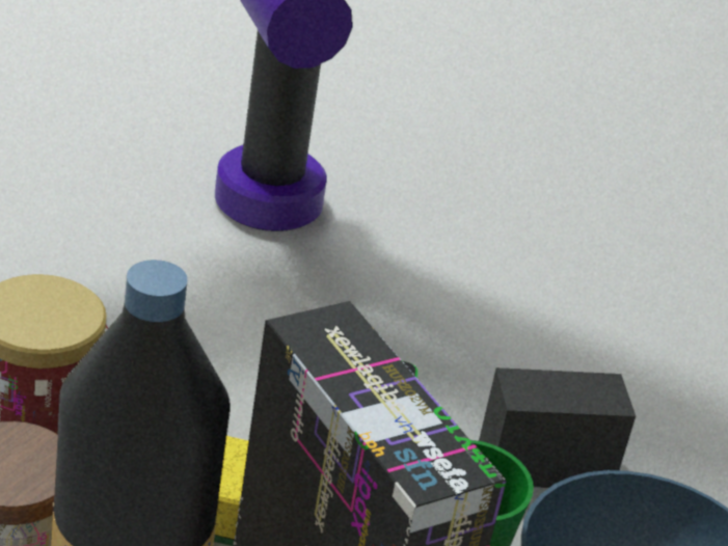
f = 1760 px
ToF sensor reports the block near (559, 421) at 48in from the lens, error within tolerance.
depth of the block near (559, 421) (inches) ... 48
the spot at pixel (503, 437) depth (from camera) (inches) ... 48
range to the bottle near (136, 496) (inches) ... 35
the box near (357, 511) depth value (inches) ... 37
